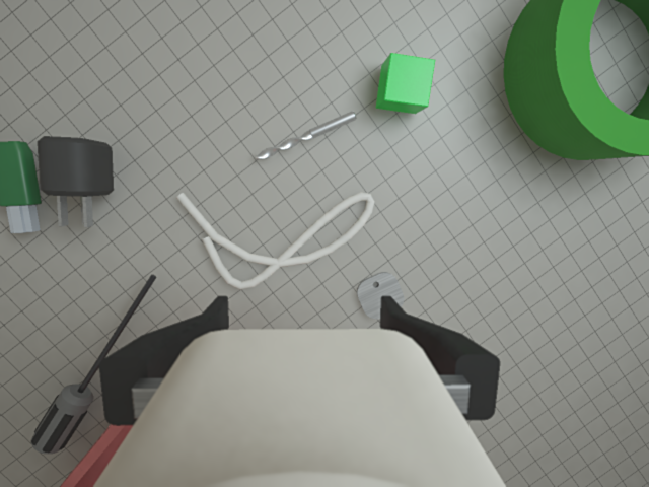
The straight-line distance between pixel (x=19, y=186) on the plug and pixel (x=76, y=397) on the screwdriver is 123 millimeters.
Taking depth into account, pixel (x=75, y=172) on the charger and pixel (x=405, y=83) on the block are 171 millimeters apart.
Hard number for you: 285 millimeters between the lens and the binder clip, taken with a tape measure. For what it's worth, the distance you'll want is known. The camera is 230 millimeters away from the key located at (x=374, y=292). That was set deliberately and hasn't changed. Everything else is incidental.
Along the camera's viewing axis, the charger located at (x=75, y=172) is 181 millimeters out.
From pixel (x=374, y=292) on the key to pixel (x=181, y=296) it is 110 millimeters.
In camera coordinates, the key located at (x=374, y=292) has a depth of 230 millimeters.
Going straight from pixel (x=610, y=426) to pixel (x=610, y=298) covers 86 millimeters.
